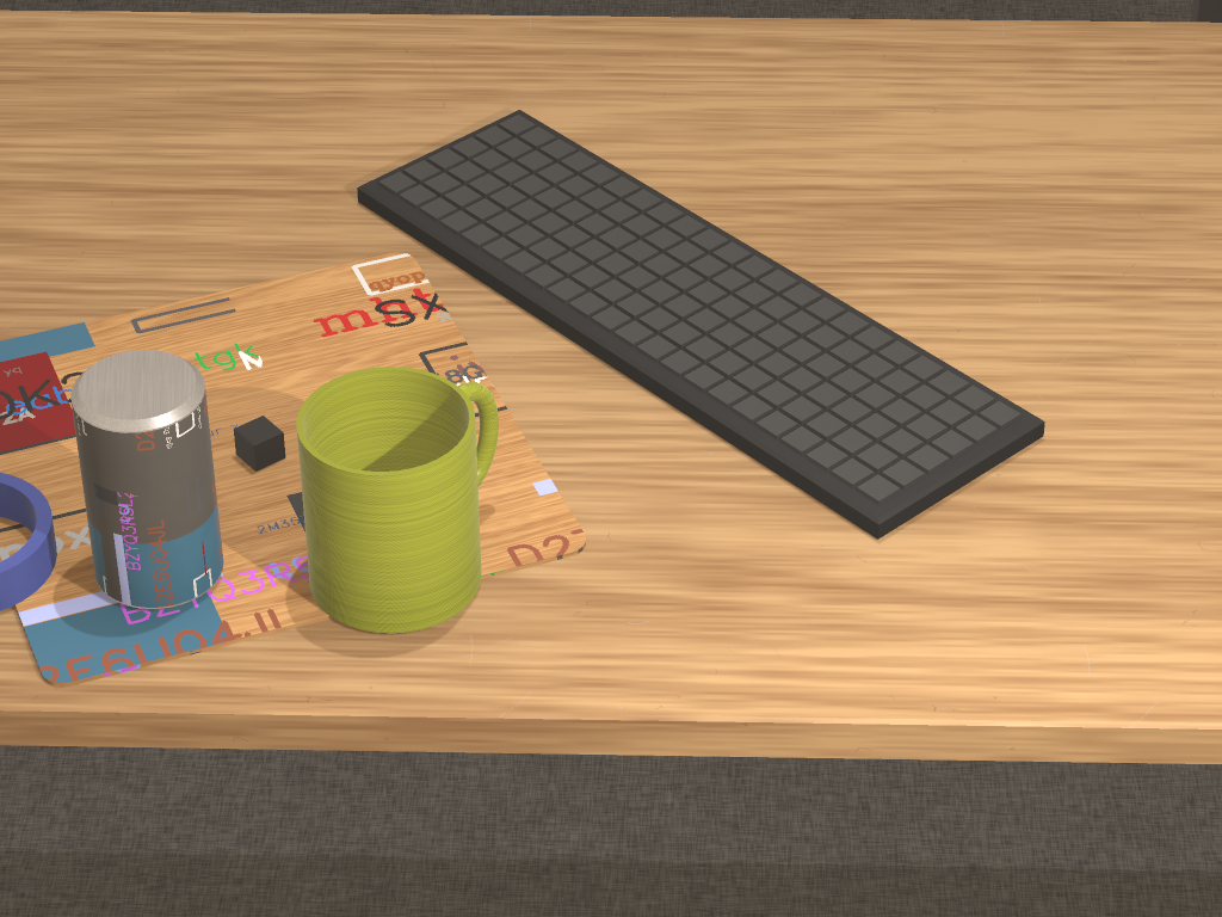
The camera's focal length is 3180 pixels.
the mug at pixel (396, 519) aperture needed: 0.09 metres.
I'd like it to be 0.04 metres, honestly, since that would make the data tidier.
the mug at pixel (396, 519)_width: 0.09 metres.
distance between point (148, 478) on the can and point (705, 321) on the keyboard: 0.37 metres.
